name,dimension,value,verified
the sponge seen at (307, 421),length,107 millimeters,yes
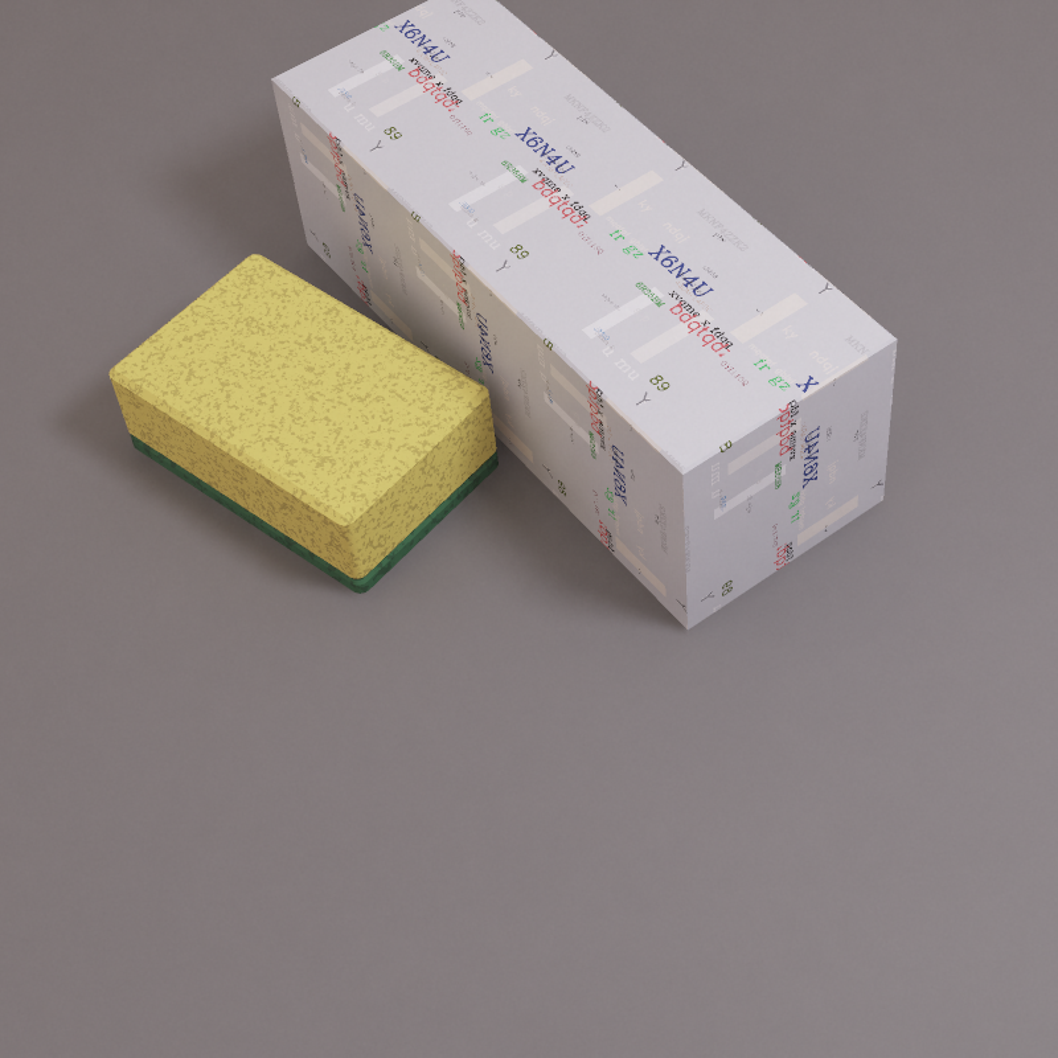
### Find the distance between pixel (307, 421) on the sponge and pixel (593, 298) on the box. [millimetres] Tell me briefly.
Going straight from pixel (307, 421) on the sponge to pixel (593, 298) on the box covers 97 millimeters.

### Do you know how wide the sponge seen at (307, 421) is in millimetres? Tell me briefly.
Measured across, the sponge seen at (307, 421) comes to 74 millimeters.

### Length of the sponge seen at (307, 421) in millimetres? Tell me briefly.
The longest visible dimension of the sponge seen at (307, 421) is 107 millimeters.

